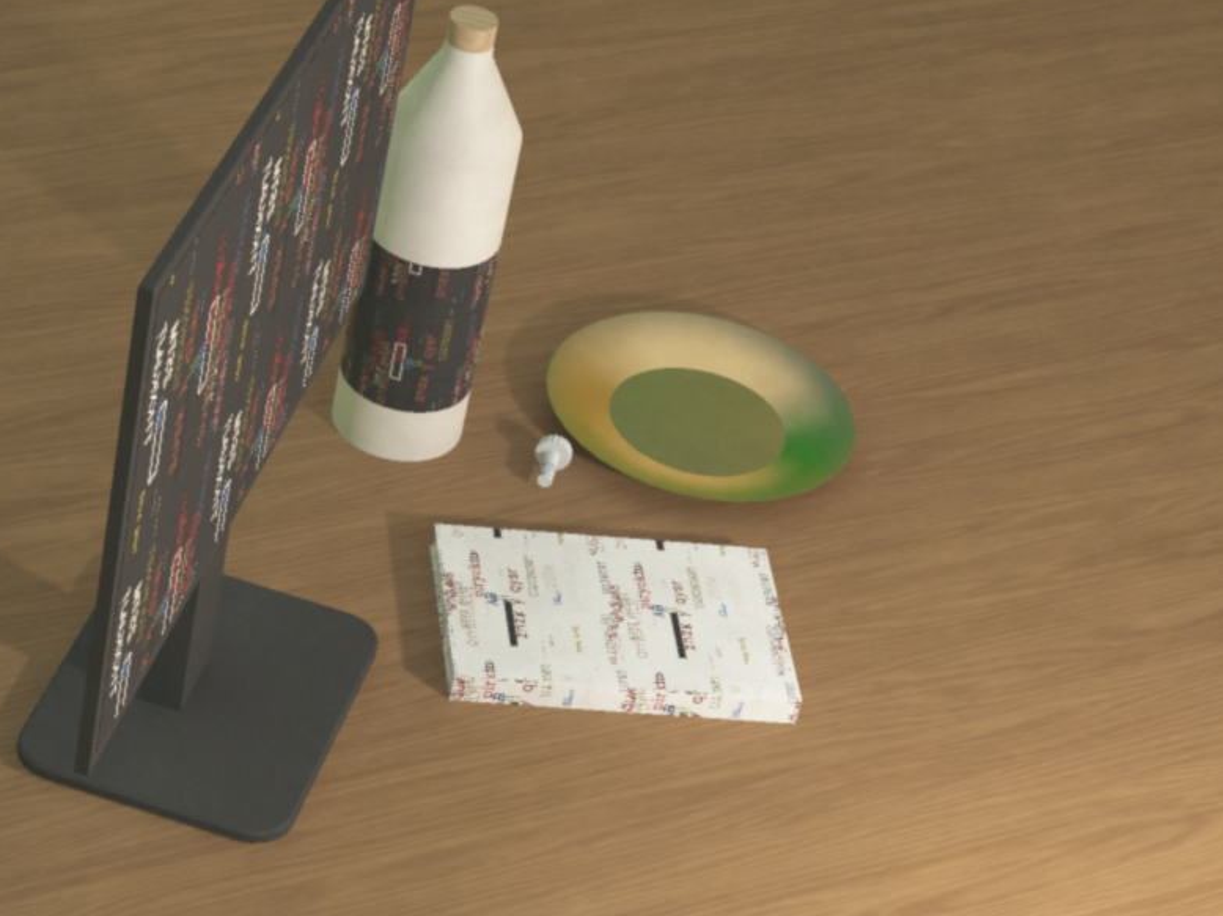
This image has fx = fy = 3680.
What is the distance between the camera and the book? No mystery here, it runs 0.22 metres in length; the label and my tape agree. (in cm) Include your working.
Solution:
Real size = 22.0 cm (given)
Edges: (439, 611), (784, 635)
Size in the image = √((784 − 439)² + (635 − 611)²) = 346 px
Depth = focal length × real size / size in the image = 3680 × 22.0 / 346 = 234.0 cm
